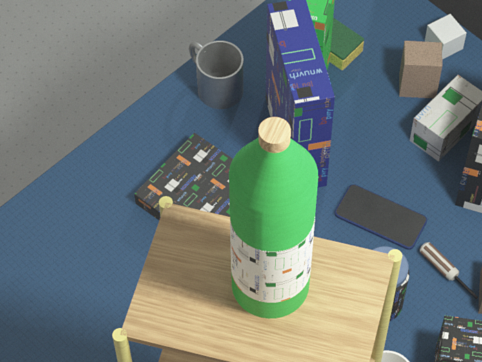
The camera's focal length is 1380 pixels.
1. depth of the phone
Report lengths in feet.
7.3 feet
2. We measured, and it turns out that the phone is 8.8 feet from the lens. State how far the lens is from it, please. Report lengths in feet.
8.8 feet
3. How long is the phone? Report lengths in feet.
0.6 feet
